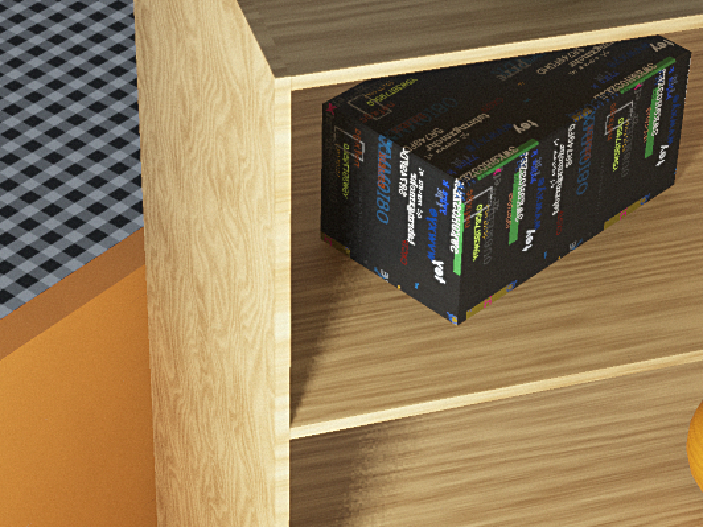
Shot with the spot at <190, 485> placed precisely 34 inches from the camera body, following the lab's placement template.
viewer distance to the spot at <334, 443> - 34 inches
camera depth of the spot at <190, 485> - 34 inches
